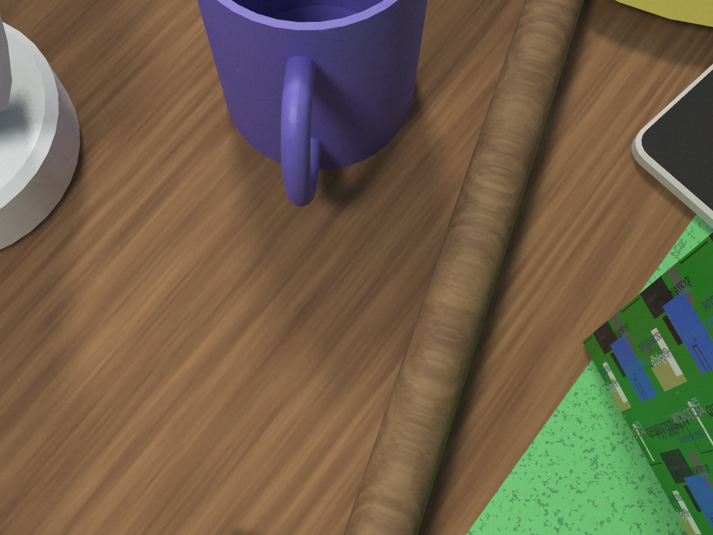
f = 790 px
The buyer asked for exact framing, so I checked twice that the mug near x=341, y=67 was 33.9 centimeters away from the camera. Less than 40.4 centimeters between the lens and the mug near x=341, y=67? yes
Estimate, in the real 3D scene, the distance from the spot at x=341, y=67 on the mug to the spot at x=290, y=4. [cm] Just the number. 13.5
